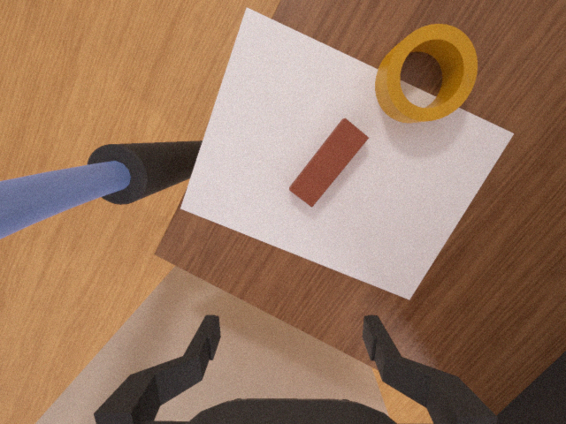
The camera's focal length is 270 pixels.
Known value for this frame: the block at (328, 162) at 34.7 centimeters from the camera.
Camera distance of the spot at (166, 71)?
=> It's 87.8 centimeters away.
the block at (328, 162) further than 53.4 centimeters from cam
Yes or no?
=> no
